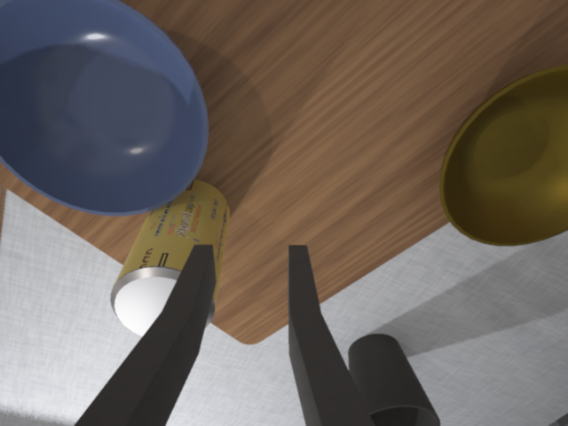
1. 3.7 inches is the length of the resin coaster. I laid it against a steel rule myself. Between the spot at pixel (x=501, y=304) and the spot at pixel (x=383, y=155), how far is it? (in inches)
9.7 inches
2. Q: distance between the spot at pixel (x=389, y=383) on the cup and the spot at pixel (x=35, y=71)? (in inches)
16 inches
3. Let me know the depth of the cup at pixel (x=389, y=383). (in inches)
15.2 inches
